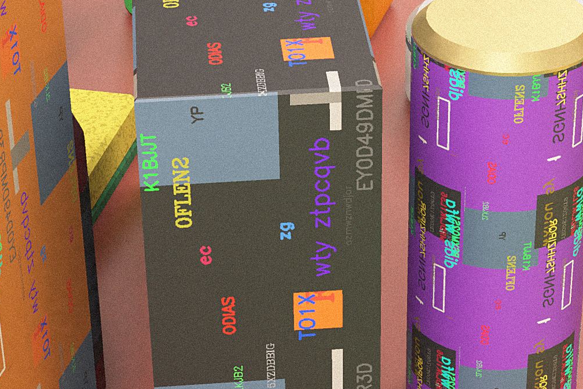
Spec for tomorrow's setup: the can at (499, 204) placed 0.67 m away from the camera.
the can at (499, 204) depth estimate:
0.526 m
